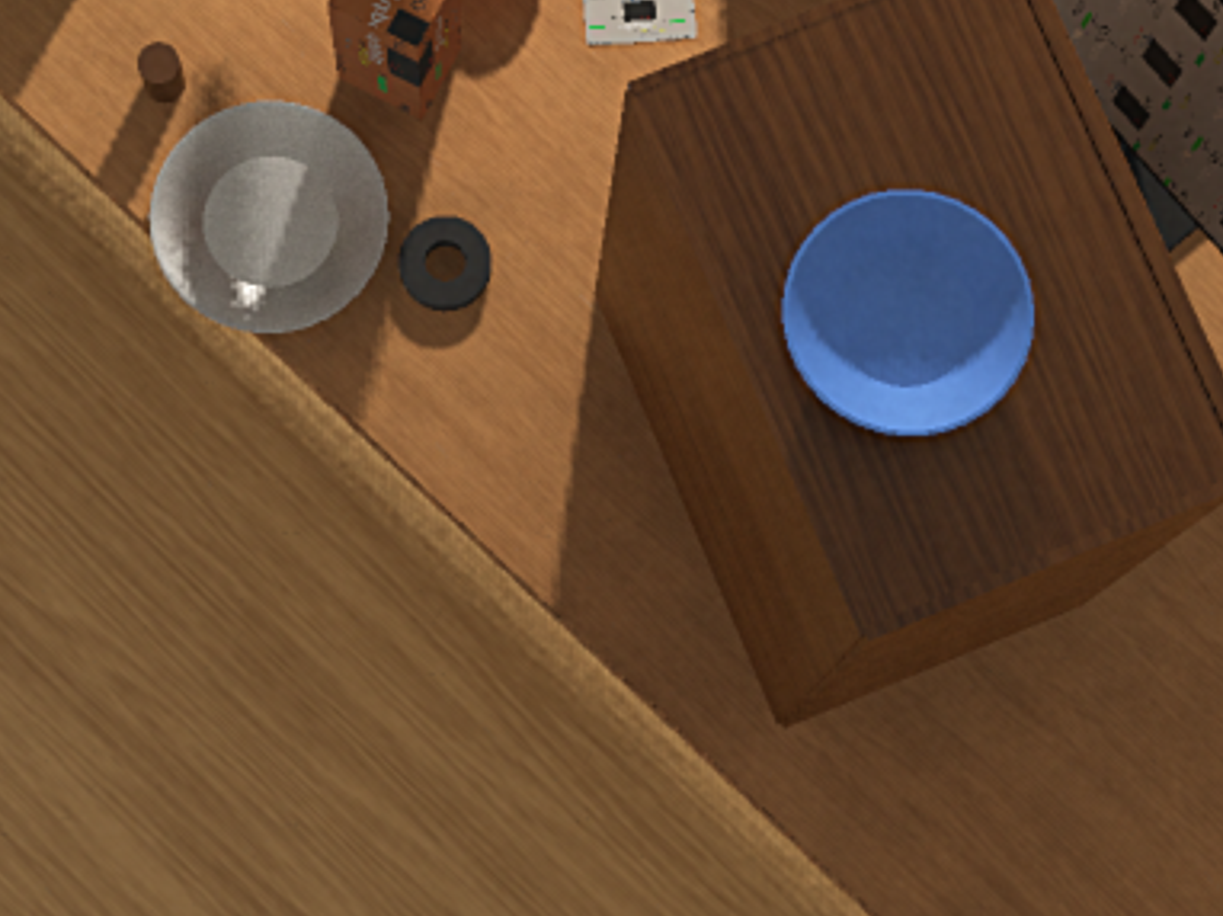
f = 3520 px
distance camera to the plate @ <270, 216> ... 271 centimeters
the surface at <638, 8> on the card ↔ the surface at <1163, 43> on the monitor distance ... 49 centimeters
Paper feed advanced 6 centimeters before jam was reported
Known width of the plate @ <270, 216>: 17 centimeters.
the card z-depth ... 261 centimeters
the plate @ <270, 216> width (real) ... 17 centimeters
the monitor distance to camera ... 229 centimeters
